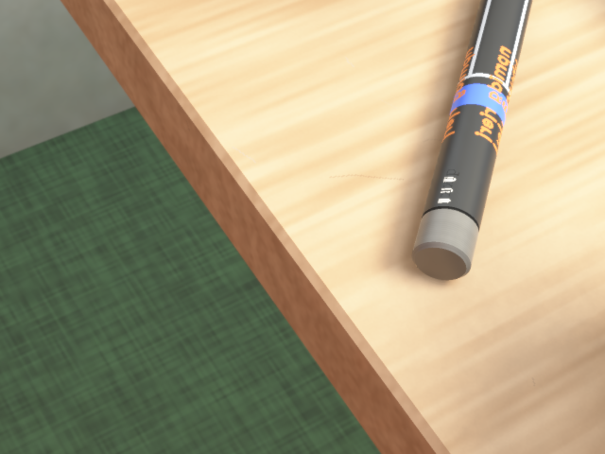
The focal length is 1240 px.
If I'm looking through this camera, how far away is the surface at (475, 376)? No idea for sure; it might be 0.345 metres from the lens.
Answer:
0.3 metres.
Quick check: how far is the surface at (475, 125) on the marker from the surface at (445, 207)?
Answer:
0.029 metres.
